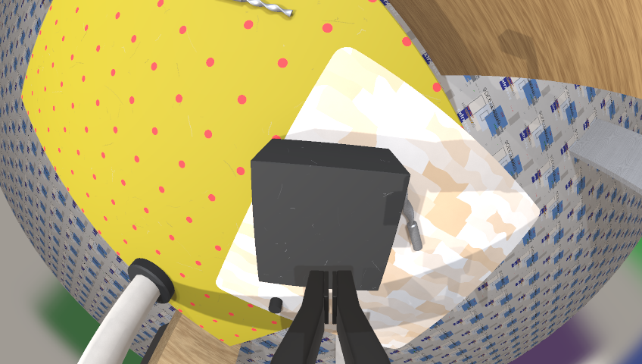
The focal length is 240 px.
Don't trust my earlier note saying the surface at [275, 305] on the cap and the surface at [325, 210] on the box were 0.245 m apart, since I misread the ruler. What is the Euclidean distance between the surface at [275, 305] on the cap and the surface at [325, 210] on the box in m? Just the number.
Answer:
0.204
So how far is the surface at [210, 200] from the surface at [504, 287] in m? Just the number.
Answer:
2.172
